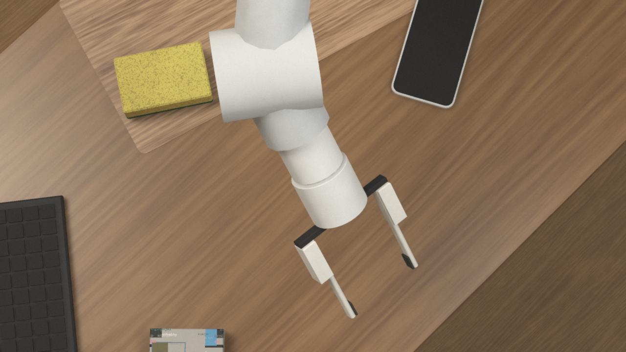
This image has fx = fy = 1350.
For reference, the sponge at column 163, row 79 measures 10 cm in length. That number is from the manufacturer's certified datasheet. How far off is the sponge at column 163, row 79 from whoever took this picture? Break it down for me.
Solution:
Physical size = 10.0 cm (from the question)
Endpoints: (119, 89), (206, 71)
Apparent size = √((206 - 119)² + (89 - 71)²) = 89 px
Distance = focal length · physical size / apparent size = 1350 · 10.0 / 89 = 151.7 cm
